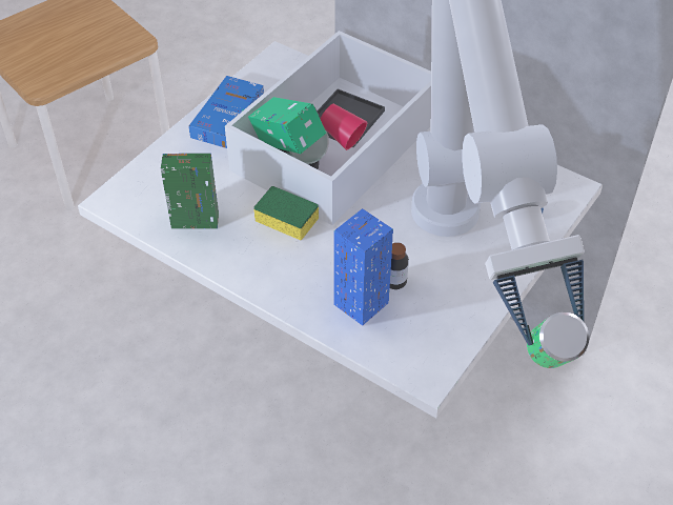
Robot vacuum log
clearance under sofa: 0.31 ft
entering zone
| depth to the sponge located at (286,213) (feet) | 6.3 |
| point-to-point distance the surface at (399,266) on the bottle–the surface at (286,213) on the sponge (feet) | 0.9 |
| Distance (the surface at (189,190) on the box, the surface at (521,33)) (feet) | 2.8 |
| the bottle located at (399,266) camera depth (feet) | 5.9 |
